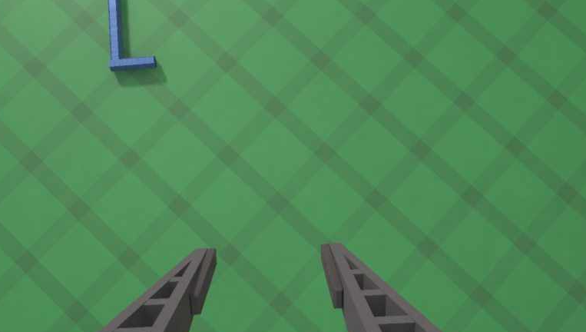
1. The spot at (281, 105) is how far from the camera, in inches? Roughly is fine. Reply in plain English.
Relative to the camera, the spot at (281, 105) sits at a depth of 8 inches.
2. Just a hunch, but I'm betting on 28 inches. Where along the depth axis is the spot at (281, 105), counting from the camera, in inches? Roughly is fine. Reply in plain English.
In camera coordinates, the spot at (281, 105) has a depth of 8 inches.
